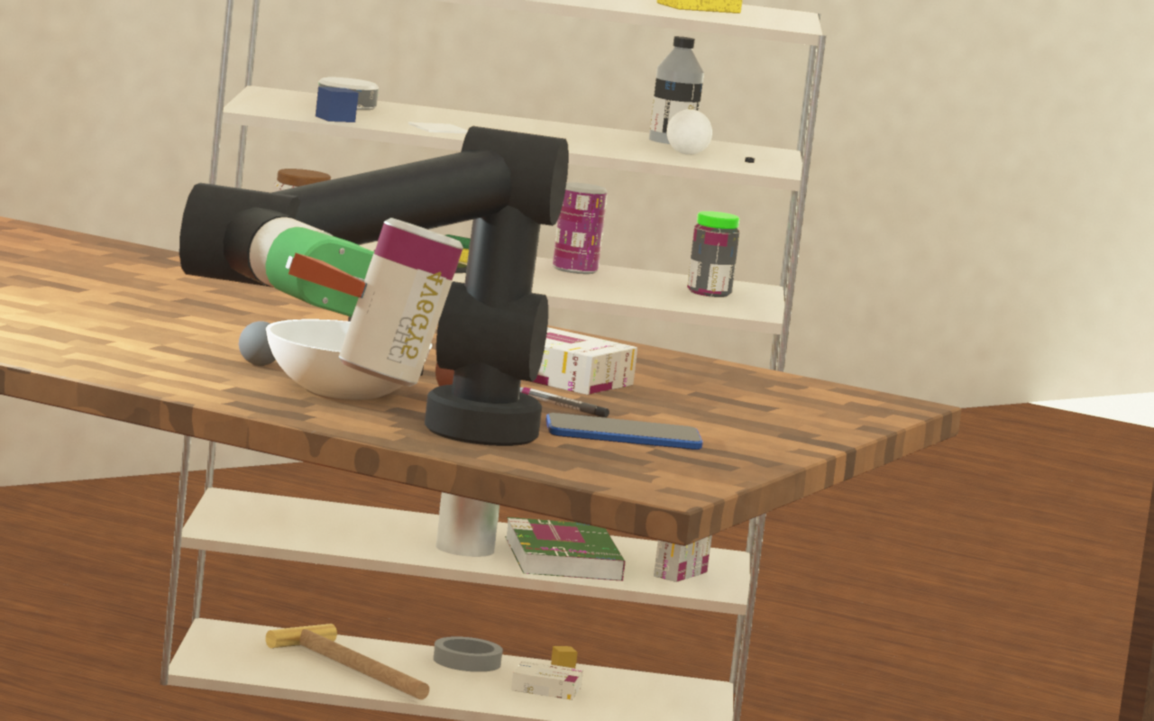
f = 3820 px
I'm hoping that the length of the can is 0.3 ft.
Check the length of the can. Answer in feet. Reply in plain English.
Along its longest axis, the can measures 0.4 ft.
